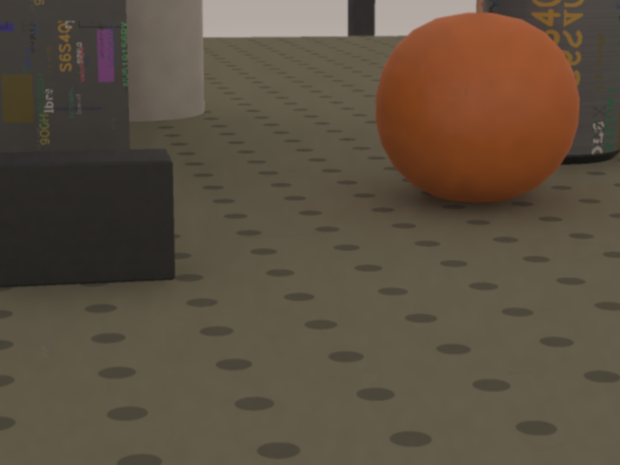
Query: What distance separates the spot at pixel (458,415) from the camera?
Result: Around 28.1 cm
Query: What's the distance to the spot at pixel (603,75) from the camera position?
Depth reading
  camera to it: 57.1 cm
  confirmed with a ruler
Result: 57.1 cm
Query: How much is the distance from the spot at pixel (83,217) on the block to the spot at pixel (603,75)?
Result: Around 27.7 cm
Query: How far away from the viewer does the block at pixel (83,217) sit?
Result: Around 37.9 cm
